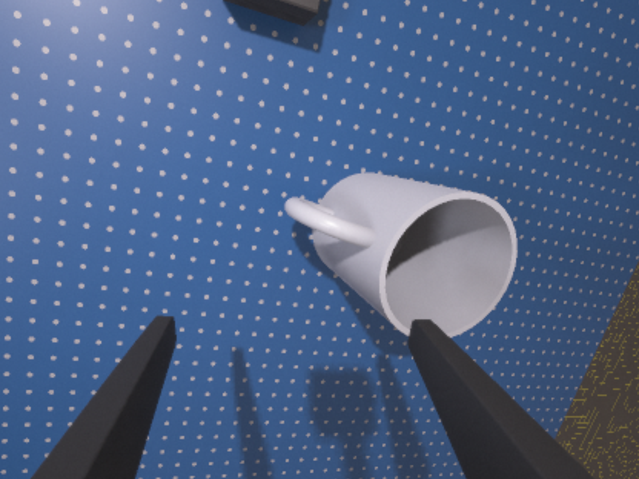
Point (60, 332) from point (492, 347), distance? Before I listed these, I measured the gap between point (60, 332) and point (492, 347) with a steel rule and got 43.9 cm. 43.9 cm
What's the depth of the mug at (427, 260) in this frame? Approximately 31.3 cm
